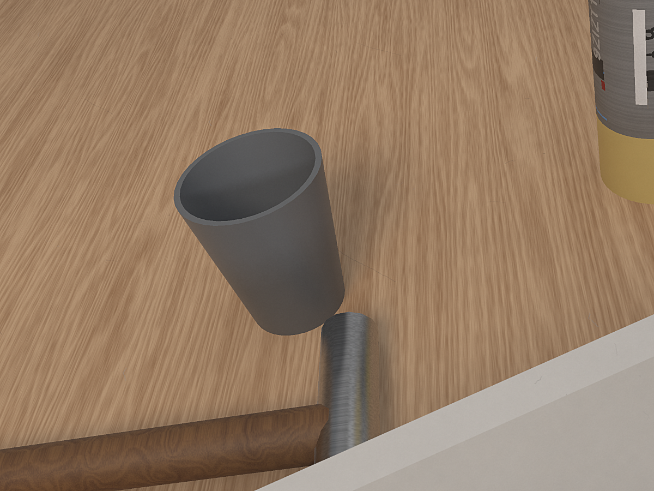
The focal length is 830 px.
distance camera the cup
36.2 centimetres from the camera.
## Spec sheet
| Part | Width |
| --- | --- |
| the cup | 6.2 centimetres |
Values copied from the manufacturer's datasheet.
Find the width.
Based on your figure, 6.2 centimetres.
